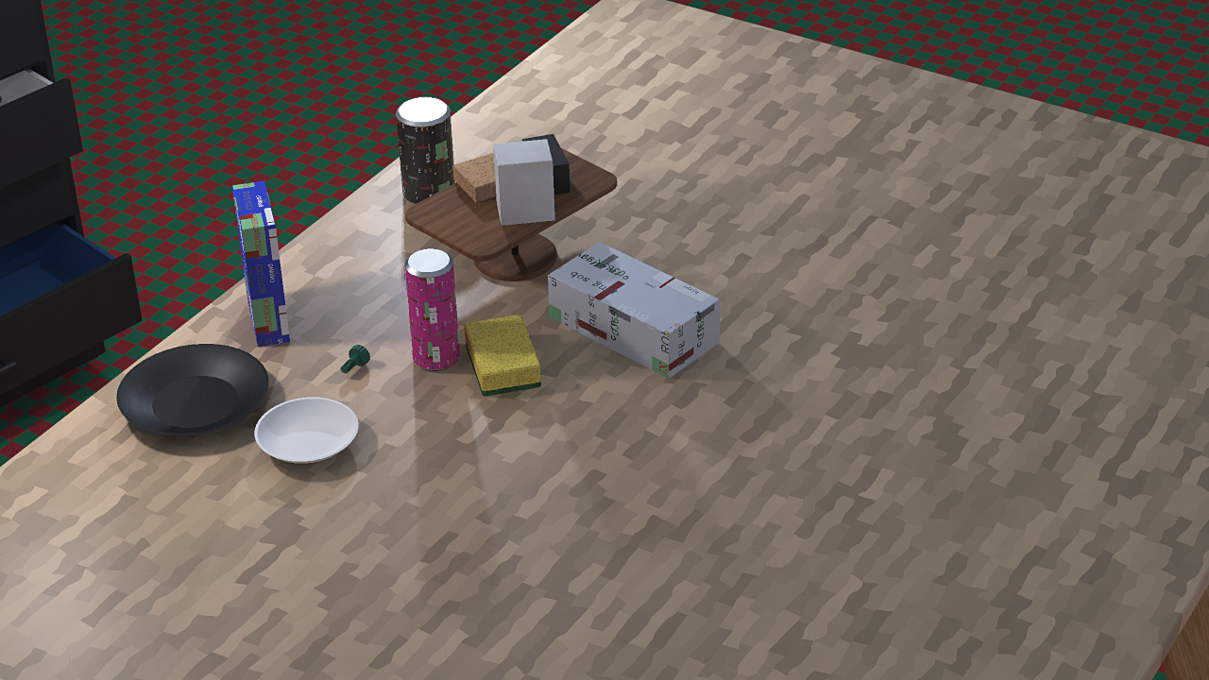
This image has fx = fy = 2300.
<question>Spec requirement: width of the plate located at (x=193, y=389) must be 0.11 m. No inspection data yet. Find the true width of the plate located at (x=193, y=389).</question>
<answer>The plate located at (x=193, y=389) has a width of 0.16 m.</answer>
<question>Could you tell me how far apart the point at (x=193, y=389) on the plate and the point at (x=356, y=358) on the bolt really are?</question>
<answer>The 3D distance between the point at (x=193, y=389) on the plate and the point at (x=356, y=358) on the bolt comes to 0.18 m.</answer>
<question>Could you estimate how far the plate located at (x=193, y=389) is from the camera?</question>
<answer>The depth of the plate located at (x=193, y=389) is 2.54 m.</answer>
